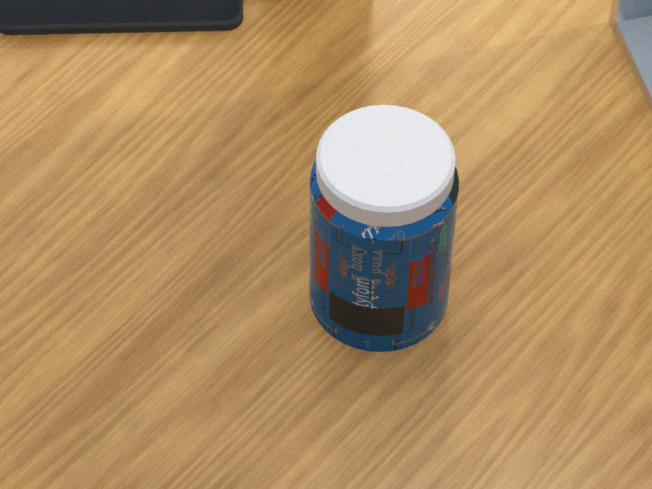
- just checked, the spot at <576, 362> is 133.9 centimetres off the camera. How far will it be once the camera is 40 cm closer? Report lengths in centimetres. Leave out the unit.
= 93.9
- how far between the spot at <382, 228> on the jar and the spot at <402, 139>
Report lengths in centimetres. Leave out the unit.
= 5.7
